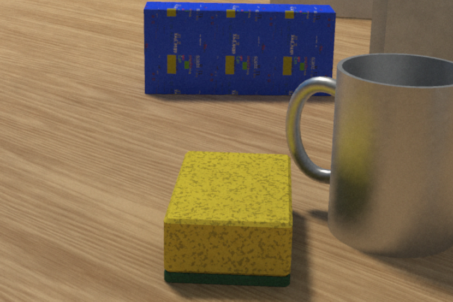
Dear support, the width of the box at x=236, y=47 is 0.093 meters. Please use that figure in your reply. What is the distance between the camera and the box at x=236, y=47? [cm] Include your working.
Physical span = 9.3 cm, as given
Edges: (238, 94), (239, 3)
Span in the image = sqrt((239 - 238)^2 + (94 - 3)^2) = 91 px
Focal length ≈ 790 px
Distance = focal length * physical span / span in the image = 790 * 9.3 / 91 = 80.7 cm
